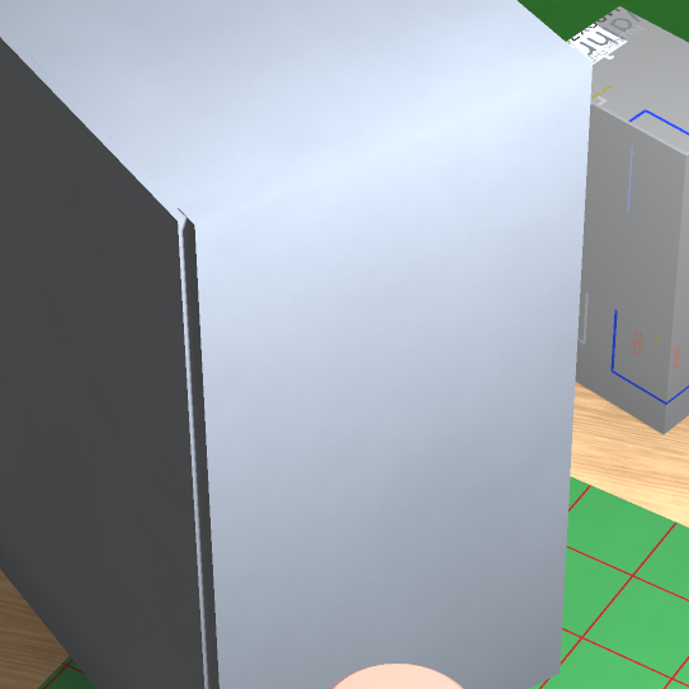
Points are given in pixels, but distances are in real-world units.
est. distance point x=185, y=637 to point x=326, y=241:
0.195 meters
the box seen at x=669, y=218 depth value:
1.401 meters
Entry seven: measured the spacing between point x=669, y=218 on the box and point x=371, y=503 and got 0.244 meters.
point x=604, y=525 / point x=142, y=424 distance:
0.311 meters
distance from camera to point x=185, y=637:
1.243 meters
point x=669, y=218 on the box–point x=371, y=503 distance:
0.244 meters
